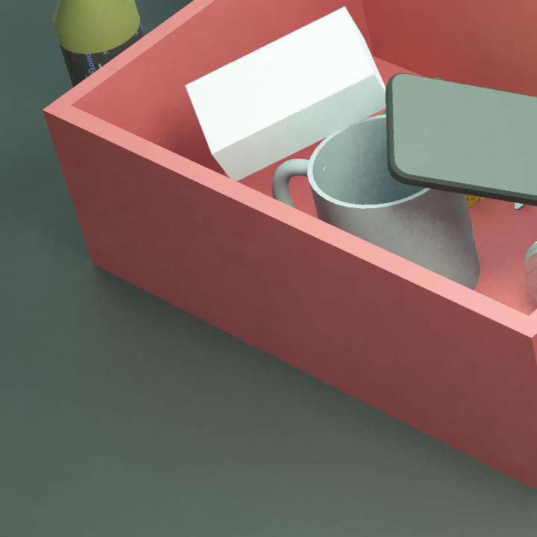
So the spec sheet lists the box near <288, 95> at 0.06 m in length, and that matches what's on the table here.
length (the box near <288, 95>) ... 0.06 m
